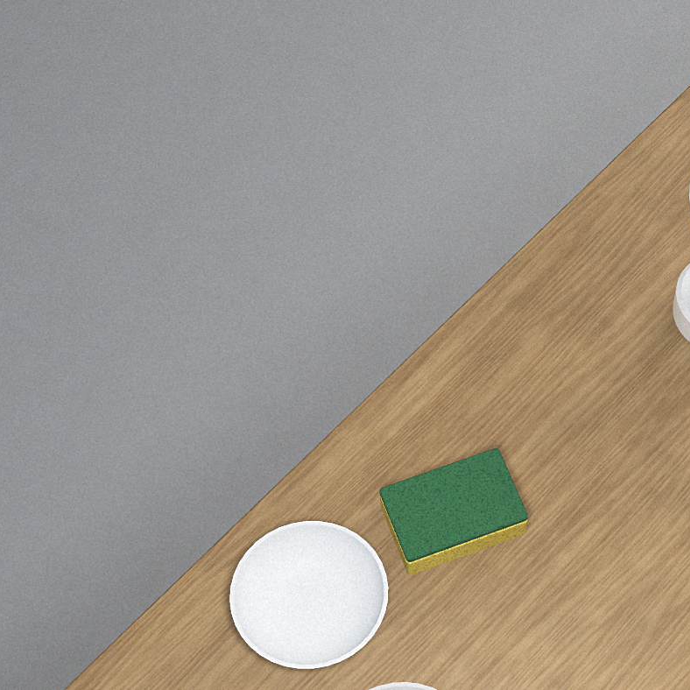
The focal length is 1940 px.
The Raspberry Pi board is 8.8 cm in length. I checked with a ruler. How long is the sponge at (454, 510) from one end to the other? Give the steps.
Distance ≈ 144.0 cm
Endpoints: (392, 533), (516, 488)
Apparent size = √((516 - 392)² + (533 - 488)²) = 132 px
Actual size = distance × apparent size / focal length = 144.0 × 132 / 1940 = 9.8 cm
